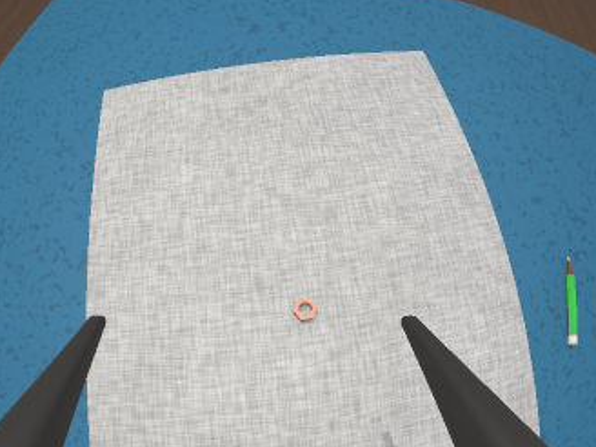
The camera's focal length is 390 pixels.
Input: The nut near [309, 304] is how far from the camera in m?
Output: about 0.299 meters
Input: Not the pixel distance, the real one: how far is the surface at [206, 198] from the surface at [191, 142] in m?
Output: about 0.065 meters
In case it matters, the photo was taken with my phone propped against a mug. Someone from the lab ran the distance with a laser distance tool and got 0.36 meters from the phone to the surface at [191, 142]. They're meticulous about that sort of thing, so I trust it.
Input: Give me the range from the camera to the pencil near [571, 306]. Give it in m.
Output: about 0.303 meters
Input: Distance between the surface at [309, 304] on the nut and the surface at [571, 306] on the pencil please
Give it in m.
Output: about 0.254 meters
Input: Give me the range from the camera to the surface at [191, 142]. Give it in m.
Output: 0.36 meters
